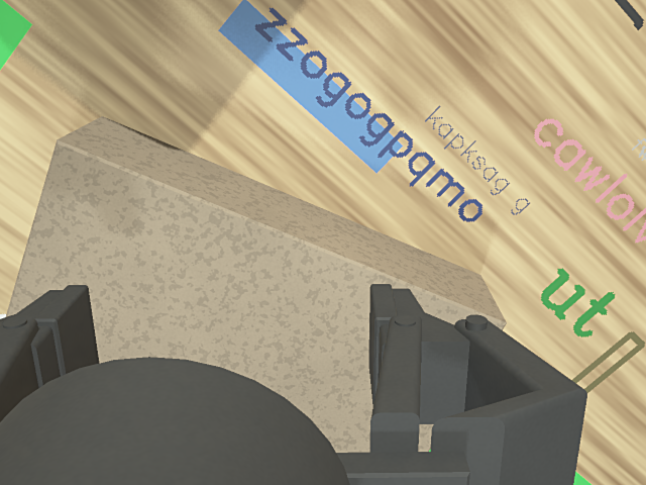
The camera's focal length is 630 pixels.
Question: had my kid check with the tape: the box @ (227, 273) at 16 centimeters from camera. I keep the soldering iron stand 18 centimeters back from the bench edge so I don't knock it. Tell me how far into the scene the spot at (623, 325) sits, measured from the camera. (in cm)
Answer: 20.1 centimeters

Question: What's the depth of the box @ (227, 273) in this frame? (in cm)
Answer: 16 centimeters

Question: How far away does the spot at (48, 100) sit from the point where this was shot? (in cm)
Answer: 17.7 centimeters

